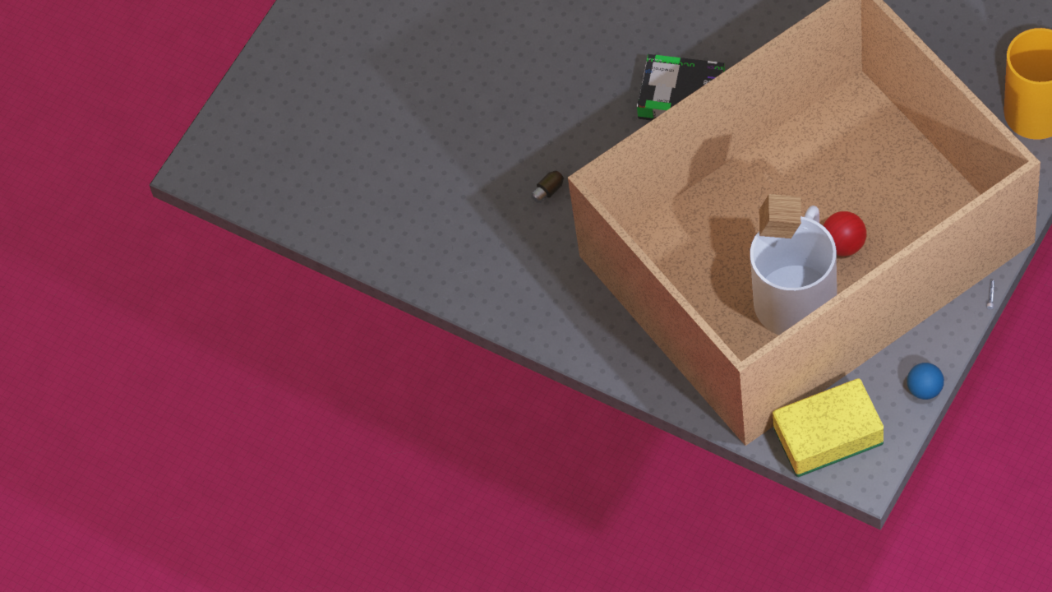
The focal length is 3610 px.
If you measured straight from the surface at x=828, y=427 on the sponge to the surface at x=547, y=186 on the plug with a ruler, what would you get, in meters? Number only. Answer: 0.44
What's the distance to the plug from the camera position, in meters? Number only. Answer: 4.02
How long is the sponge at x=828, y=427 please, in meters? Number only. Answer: 0.11
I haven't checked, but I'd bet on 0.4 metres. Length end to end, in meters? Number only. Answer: 0.11
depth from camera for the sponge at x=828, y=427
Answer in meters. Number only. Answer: 3.83
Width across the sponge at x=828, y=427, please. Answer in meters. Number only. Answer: 0.07
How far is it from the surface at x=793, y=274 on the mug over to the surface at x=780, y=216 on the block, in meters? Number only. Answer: 0.15
